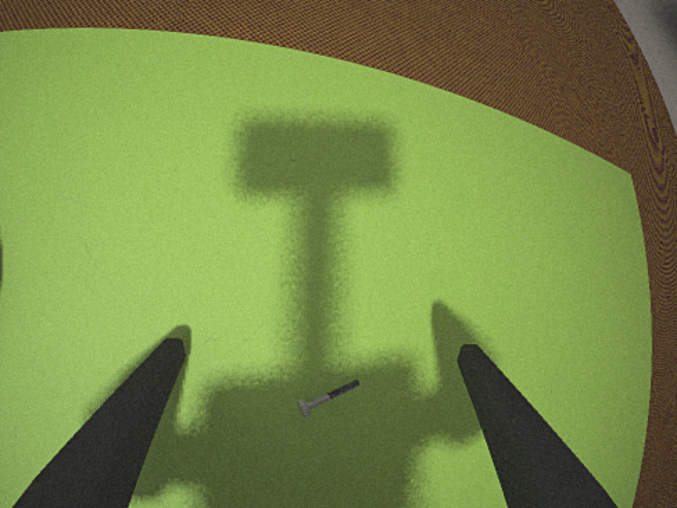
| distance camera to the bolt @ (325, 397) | 12.6 cm |
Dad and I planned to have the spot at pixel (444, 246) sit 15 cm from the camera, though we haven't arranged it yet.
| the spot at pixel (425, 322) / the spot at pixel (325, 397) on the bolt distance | 5.6 cm |
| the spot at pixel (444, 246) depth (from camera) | 16.4 cm |
